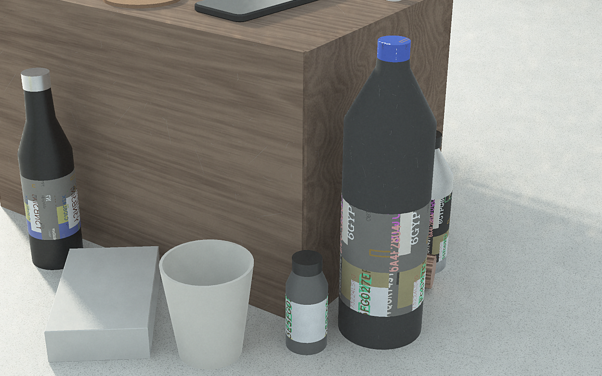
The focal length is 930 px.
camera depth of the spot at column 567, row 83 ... 167.3 centimetres.
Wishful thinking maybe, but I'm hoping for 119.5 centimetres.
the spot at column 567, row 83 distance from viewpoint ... 167.3 centimetres.
